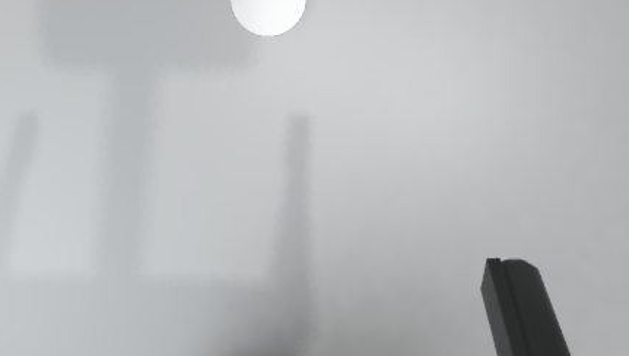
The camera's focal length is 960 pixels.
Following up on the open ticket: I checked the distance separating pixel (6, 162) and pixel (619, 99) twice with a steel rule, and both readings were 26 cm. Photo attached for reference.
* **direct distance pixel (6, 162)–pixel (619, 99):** 26 cm
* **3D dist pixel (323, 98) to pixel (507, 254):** 10 cm
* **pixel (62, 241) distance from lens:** 42 cm
